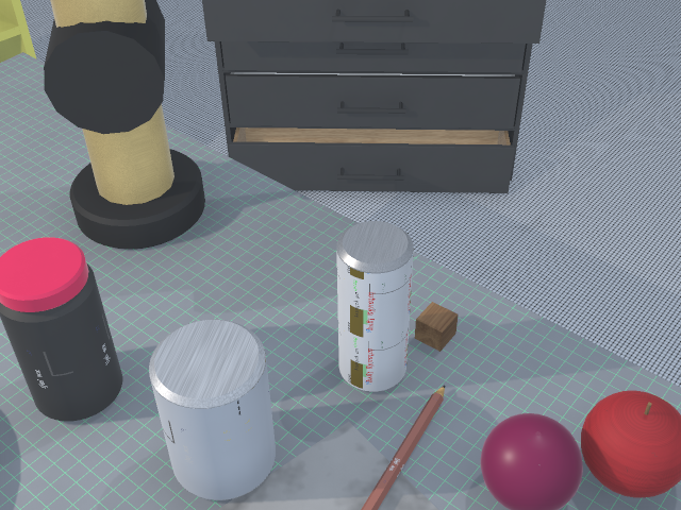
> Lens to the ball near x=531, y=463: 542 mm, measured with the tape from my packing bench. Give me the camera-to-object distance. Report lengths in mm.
542 mm.
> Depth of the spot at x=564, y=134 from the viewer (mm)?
2121 mm.
